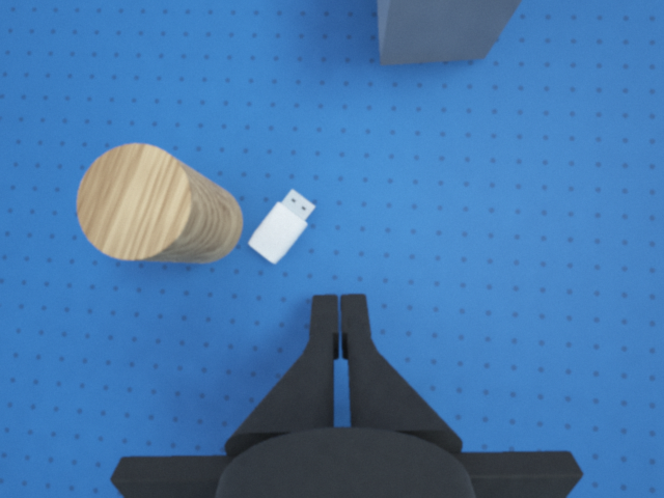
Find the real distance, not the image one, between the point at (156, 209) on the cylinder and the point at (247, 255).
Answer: around 5.7 cm
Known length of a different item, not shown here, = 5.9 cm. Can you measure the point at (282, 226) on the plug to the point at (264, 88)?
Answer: around 7.4 cm
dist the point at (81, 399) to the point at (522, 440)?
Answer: around 21.2 cm
